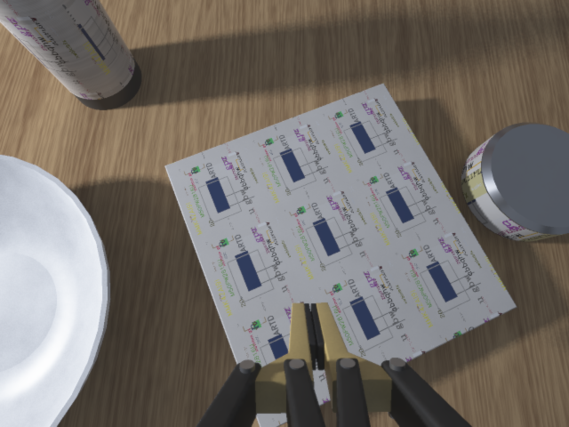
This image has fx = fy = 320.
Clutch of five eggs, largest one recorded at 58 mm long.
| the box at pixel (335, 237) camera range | 215 mm. |
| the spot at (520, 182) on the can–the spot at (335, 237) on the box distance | 133 mm. |
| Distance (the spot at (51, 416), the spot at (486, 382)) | 273 mm. |
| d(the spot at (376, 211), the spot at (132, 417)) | 213 mm. |
